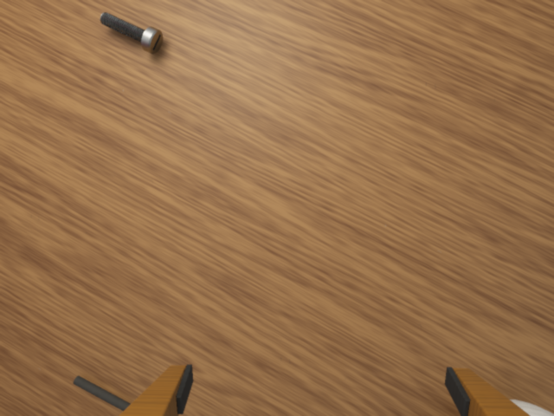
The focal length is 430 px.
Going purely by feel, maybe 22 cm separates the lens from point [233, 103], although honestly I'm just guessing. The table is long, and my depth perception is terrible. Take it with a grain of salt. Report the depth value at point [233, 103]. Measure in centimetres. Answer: Approximately 26.6 cm
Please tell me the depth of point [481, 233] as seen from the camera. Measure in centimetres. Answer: Approximately 24.8 cm
